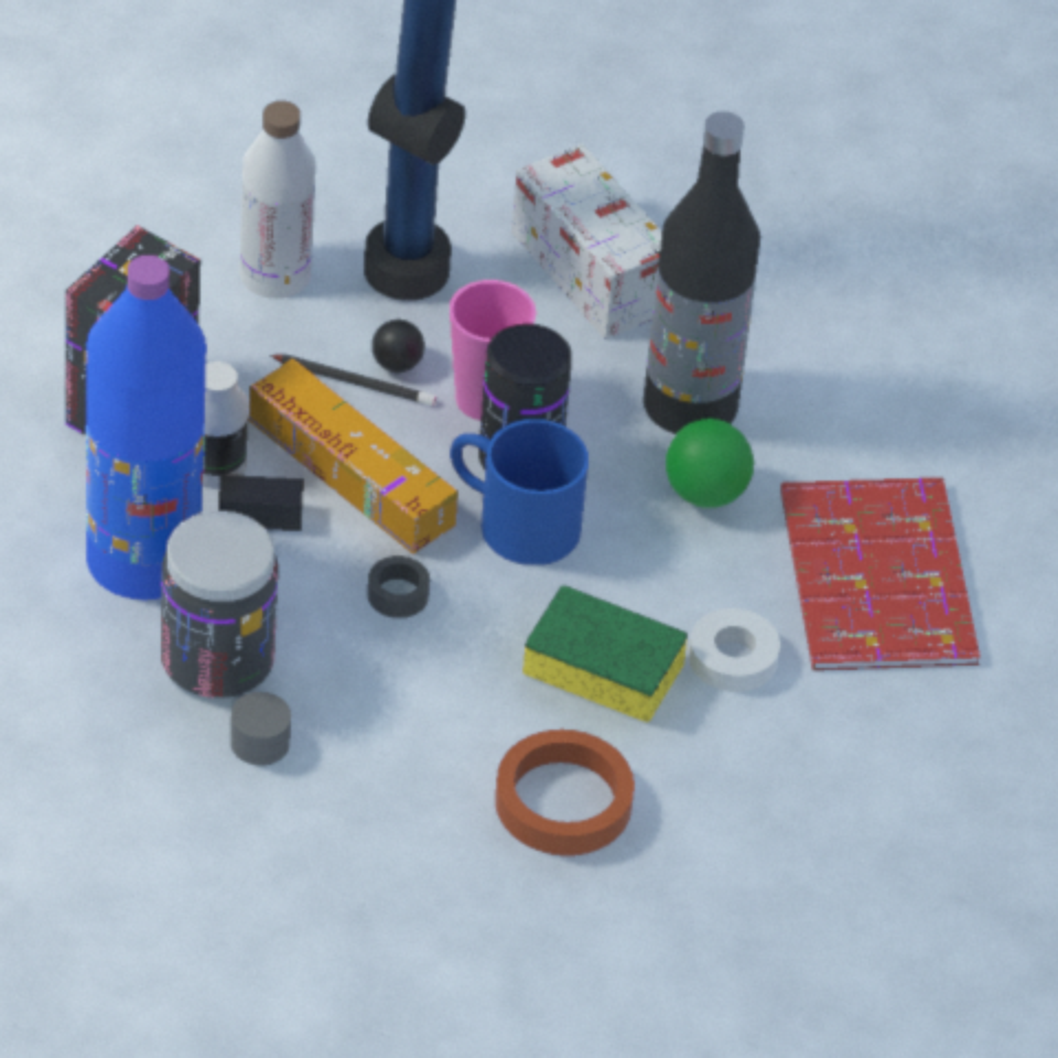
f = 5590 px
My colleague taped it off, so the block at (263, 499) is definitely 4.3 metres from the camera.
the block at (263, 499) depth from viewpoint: 4.3 metres
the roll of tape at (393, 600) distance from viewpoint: 4.2 metres
